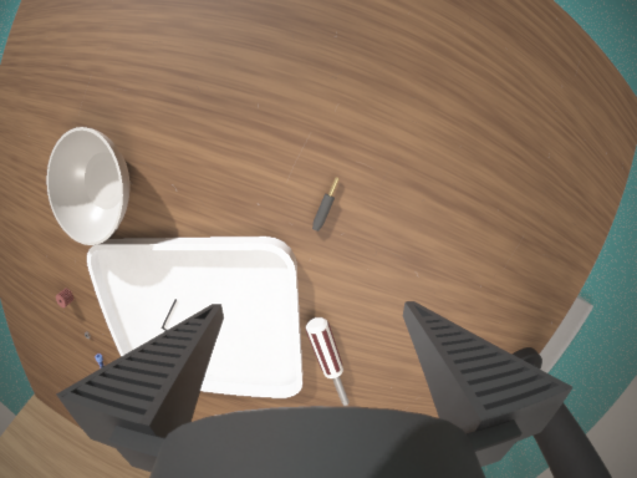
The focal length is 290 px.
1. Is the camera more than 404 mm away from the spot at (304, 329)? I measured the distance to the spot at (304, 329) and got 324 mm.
Nope.
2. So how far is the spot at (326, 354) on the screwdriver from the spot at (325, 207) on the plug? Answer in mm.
164 mm.
